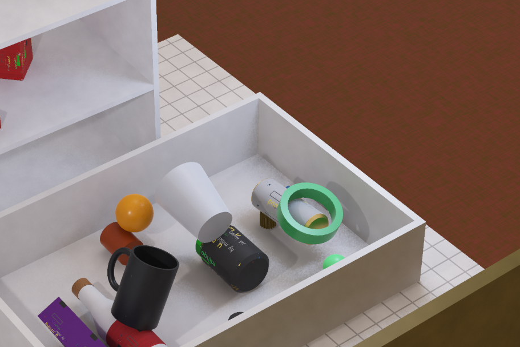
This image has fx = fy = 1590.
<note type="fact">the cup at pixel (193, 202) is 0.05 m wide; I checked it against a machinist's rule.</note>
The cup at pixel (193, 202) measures 0.05 m across.
